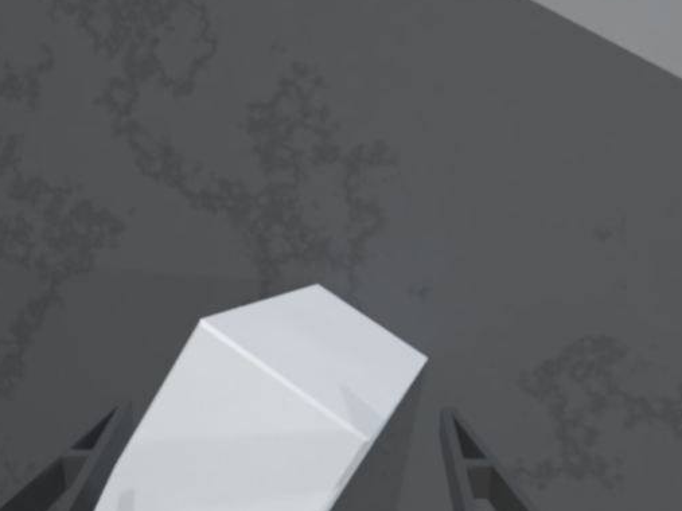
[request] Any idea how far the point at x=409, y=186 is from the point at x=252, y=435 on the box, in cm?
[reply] ~10.3 centimeters
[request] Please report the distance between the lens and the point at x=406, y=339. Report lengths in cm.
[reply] ~22.1 centimeters
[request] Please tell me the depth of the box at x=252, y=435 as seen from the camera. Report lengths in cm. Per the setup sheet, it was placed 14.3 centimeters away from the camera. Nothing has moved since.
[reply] 14.3 centimeters
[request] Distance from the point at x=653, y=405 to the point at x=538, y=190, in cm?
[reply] ~7 centimeters
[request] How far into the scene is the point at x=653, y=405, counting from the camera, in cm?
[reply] ~20.5 centimeters
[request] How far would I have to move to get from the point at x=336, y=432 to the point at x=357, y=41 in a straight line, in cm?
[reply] ~13.1 centimeters
